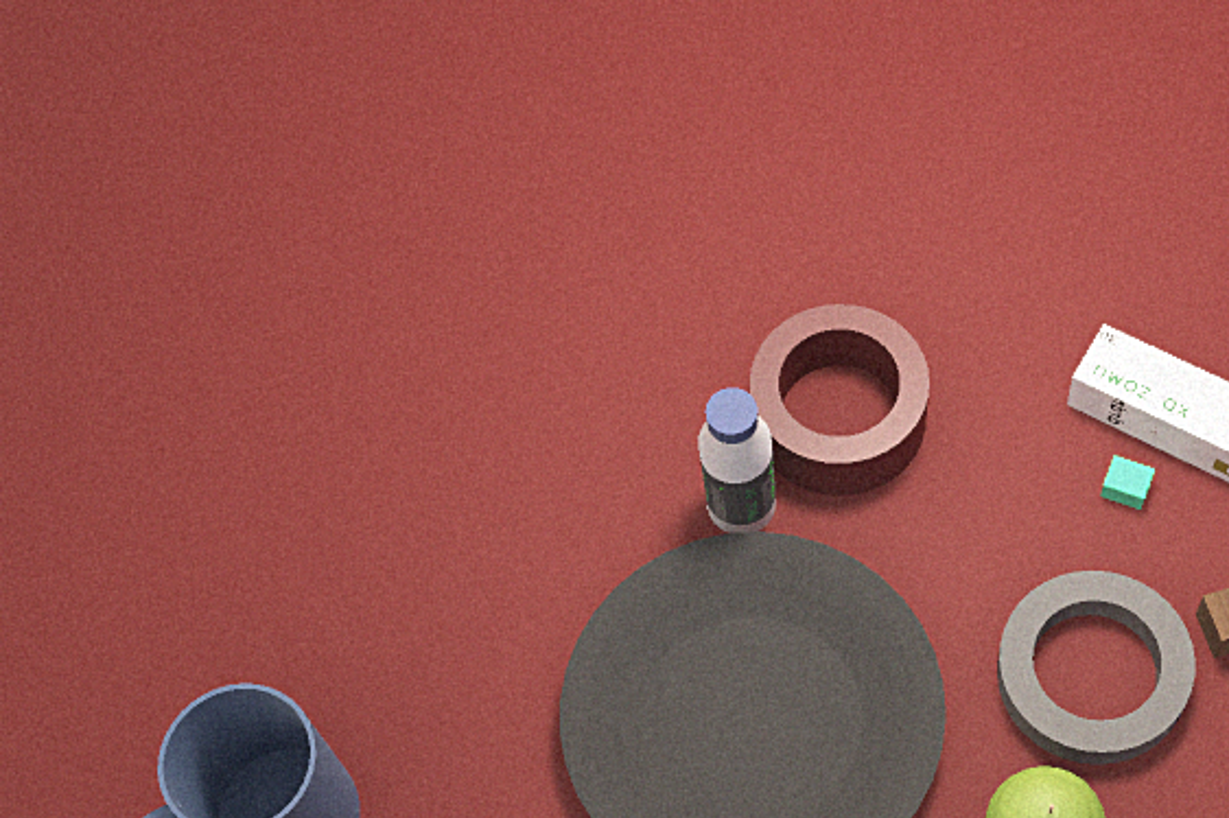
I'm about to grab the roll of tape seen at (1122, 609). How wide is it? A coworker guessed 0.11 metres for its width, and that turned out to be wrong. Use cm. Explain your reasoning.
Depth ≈ 121.9 cm
Endpoints: (998, 668), (1192, 668)
Size in the image = 1192 − 998 = 194 px
Focal length ≈ 2050 px
Physical size = depth × size in the image / focal length = 121.9 × 194 / 2050 = 11.5 cm
